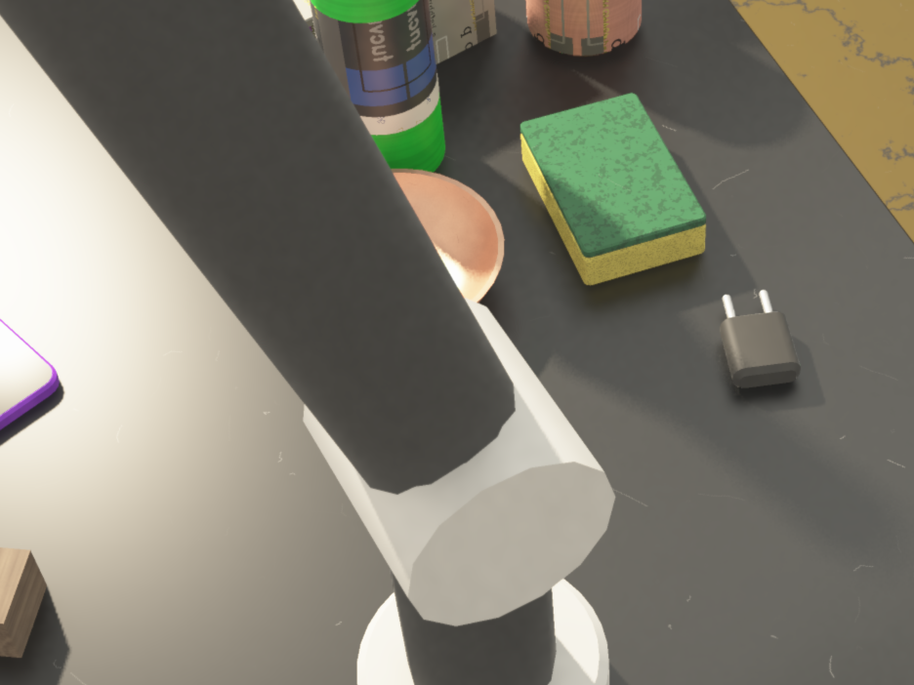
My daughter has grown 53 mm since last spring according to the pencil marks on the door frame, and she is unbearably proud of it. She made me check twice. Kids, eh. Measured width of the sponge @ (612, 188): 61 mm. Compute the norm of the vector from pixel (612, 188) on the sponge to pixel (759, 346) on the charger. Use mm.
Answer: 103
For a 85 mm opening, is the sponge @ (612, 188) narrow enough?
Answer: yes
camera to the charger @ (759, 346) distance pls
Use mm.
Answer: 742
